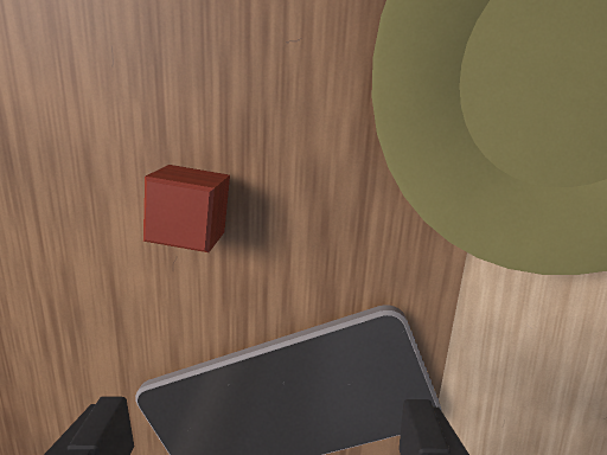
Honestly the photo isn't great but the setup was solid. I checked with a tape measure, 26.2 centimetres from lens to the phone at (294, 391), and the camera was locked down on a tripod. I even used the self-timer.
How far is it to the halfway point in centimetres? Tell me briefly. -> It works out to 13.1 centimetres.
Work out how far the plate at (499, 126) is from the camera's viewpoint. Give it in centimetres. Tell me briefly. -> The camera is 20.6 centimetres from the plate at (499, 126).
